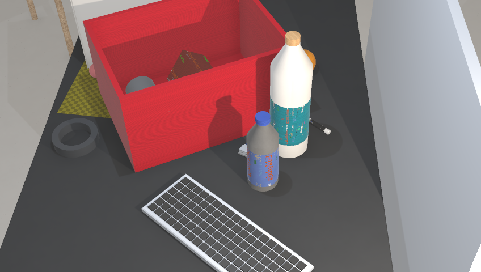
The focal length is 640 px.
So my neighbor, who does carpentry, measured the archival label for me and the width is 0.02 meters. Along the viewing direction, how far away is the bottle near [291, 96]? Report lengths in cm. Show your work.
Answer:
True size ≈ 8.6 cm
Endpoints: (270, 93), (310, 95)
Size in the image = sqrt((310 - 270)^2 + (95 - 93)^2) = 40 px
Depth = focal length * true size / size in the image = 640 * 8.6 / 40 = 137.6 cm
